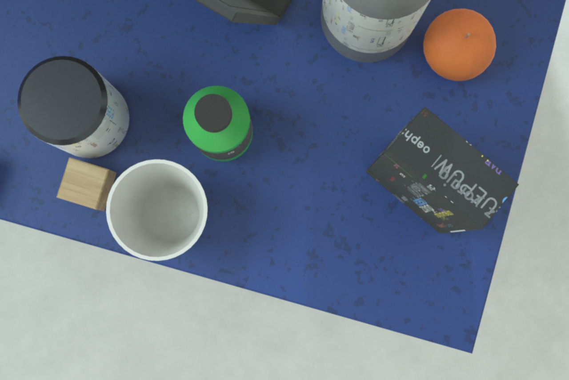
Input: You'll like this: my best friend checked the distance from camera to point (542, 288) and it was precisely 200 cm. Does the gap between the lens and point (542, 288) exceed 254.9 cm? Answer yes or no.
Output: no
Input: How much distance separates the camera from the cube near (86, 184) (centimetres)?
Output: 99.5 cm
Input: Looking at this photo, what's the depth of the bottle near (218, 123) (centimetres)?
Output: 89.8 cm
